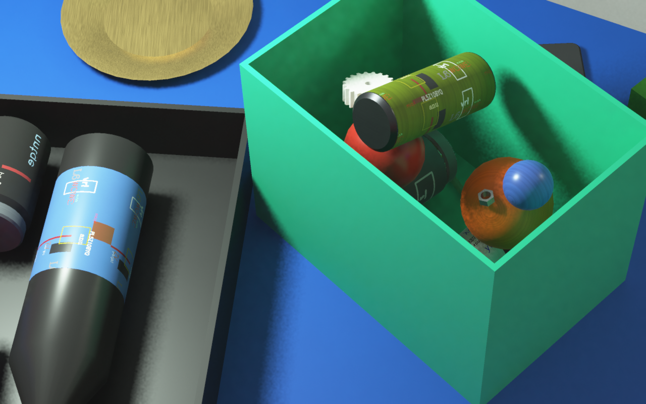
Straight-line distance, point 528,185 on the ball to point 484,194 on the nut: 0.06 meters.
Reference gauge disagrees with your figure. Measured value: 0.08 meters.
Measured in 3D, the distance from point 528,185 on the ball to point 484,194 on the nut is 0.08 meters.
